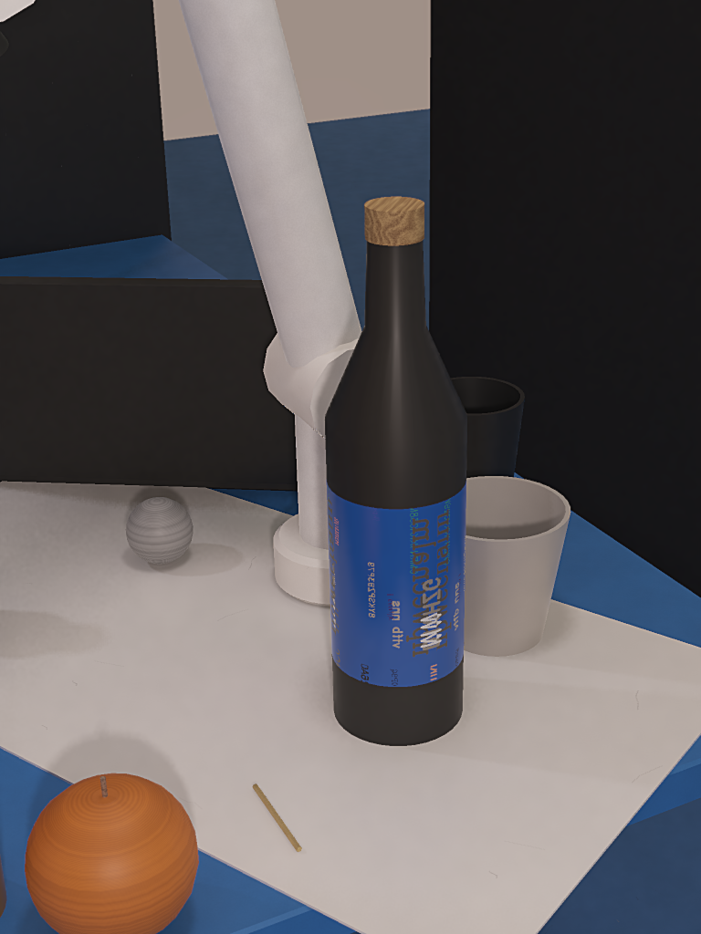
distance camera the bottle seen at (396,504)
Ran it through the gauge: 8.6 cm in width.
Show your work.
Real size ≈ 8.6 cm, as given
Opposite edges: (326, 471), (465, 471)
Size in the image = 465 − 326 = 139 px
Focal length ≈ 1380 px
Depth = focal length × real size / size in the image = 1380 × 8.6 / 139 = 85.4 cm
